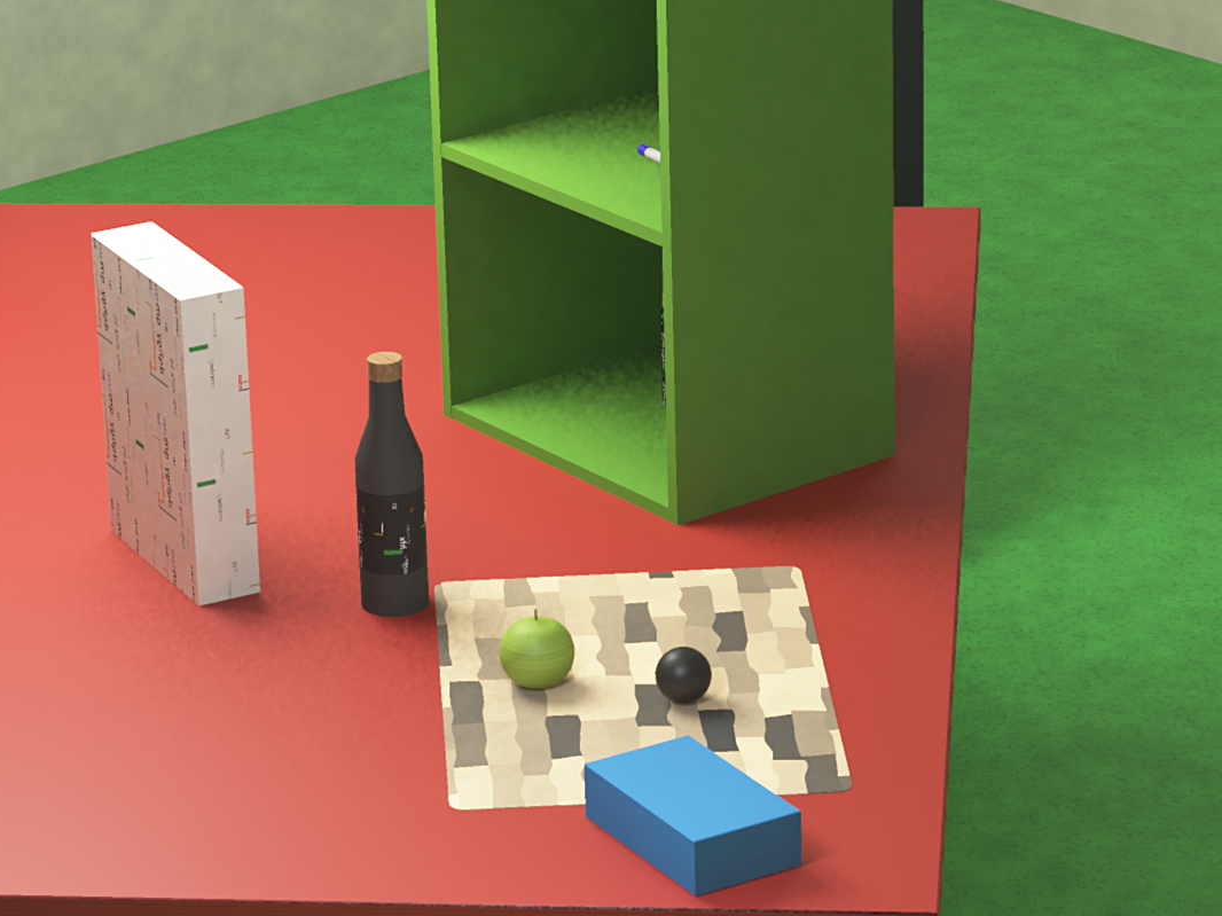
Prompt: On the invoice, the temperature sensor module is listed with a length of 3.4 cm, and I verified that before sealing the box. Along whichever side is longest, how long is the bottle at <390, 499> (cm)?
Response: 24 cm.

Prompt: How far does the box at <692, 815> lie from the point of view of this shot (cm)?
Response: 397 cm.

